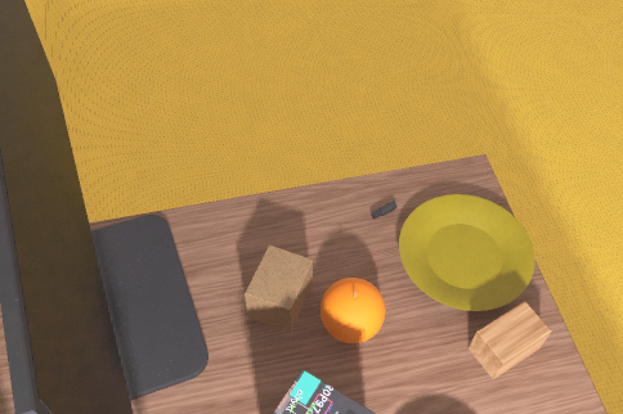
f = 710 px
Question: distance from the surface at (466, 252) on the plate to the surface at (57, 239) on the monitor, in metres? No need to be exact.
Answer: 0.51 m

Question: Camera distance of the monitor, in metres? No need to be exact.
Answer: 0.49 m

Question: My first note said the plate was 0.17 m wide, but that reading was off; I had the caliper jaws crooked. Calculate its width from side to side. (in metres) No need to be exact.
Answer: 0.16 m

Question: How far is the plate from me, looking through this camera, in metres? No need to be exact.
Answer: 0.85 m

